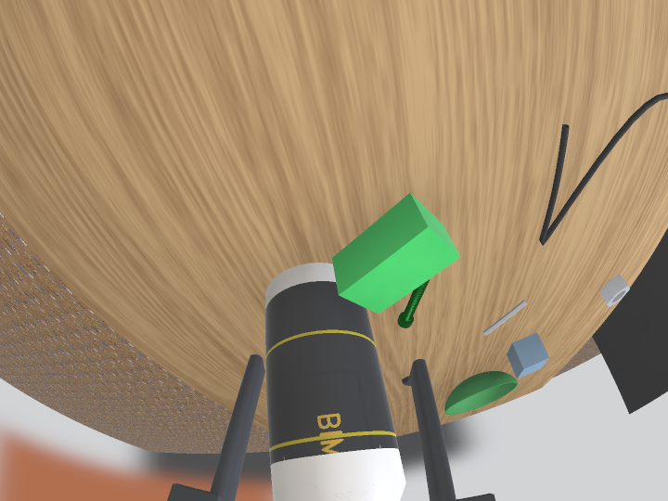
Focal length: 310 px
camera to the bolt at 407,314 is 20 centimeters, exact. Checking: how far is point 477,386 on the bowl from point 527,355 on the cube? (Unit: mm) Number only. 70
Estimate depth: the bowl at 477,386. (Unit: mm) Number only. 314
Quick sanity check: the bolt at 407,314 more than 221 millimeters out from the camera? No.
